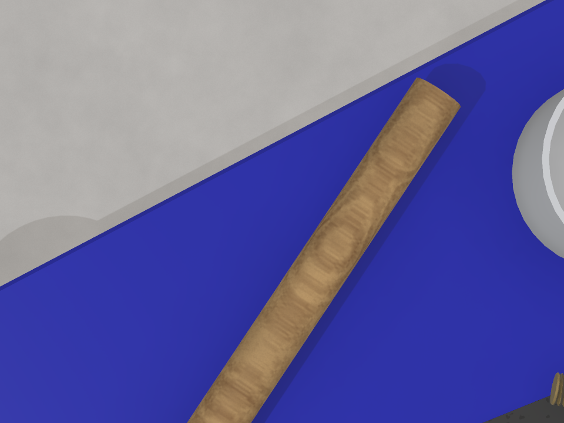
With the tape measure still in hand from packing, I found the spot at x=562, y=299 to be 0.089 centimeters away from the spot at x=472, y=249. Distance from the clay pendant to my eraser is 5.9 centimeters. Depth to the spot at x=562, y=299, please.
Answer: around 105.6 centimeters
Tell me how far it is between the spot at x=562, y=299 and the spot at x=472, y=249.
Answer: Roughly 4.9 centimeters. The 0.089 centimeters figure must have the wrong number or unit.
